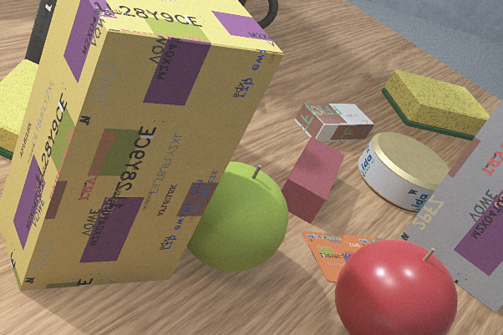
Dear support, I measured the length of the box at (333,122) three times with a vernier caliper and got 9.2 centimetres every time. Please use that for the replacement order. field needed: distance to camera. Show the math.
Physical span ≈ 9.2 cm (as stated)
Edge pixels: (295, 121), (372, 123)
Span in the image = √((372 - 295)² + (123 - 121)²) = 77 px
Focal length ≈ 720 px
Distance = focal length · physical span / span in the image = 720 · 9.2 / 77 = 86.0 cm
